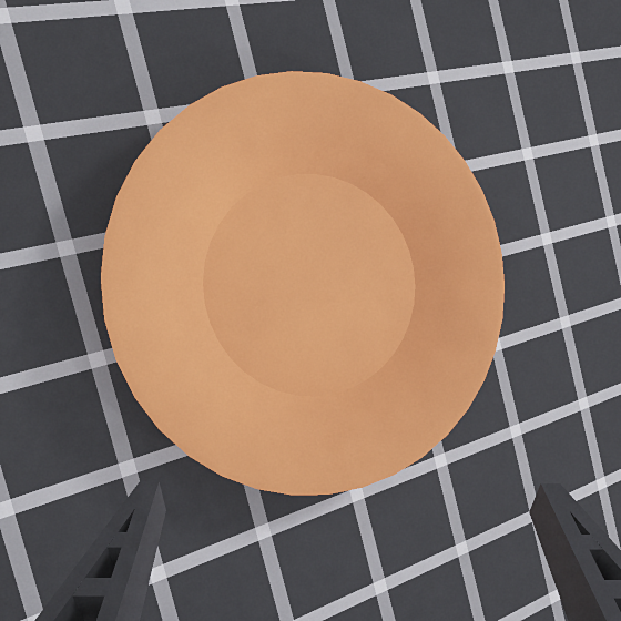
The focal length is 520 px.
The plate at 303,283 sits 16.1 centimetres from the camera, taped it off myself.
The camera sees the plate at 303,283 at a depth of 16.1 centimetres.
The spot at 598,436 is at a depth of 19.9 centimetres.
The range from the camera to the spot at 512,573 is 18.6 centimetres.
